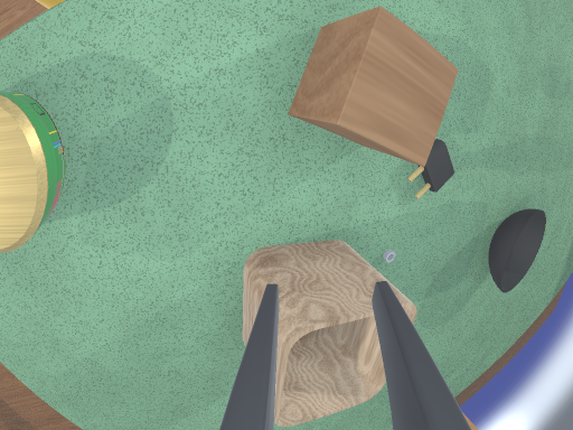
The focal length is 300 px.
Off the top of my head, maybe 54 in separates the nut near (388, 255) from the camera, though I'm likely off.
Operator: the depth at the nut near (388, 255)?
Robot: The nut near (388, 255) sits about 9 in away.
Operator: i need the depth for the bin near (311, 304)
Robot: Depth: 6 in.
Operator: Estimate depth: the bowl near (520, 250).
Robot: The depth is 13 in.
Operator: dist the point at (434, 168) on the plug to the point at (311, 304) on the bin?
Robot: I get 6 in.
